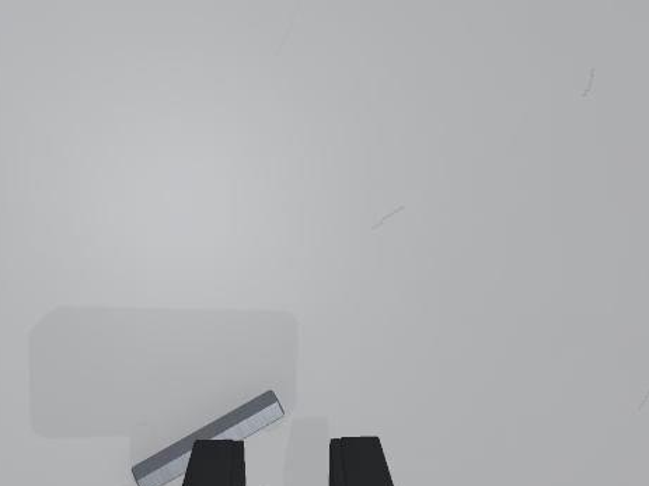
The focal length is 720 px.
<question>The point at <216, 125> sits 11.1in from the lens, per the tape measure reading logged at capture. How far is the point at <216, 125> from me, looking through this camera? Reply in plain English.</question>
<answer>That's 11.1in.</answer>
